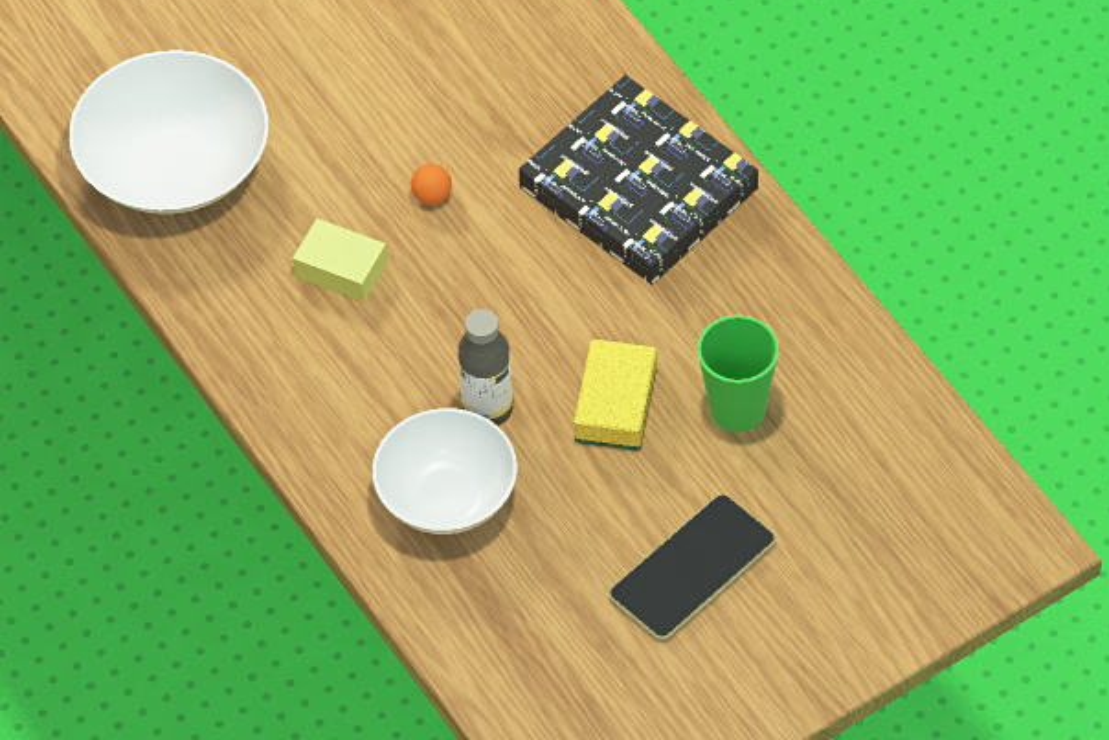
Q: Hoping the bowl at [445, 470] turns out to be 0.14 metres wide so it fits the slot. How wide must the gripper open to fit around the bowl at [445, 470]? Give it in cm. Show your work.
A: Depth ≈ 443.1 cm
Edges: (398, 516), (491, 423)
Span in pixels = √((491 − 398)² + (516 − 423)²) = 132 px
Focal length ≈ 4800 px
Actual span = depth × span in pixels ÷ focal length = 443.1 × 132 ÷ 4800 = 12.2 cm
